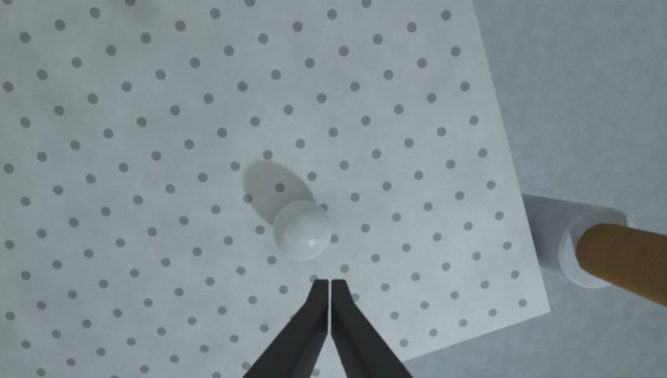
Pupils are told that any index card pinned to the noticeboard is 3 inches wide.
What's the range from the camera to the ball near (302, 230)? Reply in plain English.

8.2 inches, roughly.

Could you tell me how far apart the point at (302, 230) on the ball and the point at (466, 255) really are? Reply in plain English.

Around 7.6 inches.

